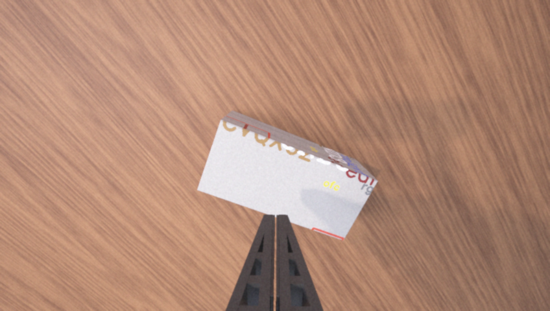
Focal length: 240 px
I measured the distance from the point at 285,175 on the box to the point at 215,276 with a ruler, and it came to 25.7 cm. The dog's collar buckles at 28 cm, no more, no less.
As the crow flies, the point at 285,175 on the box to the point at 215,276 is 25.7 cm.
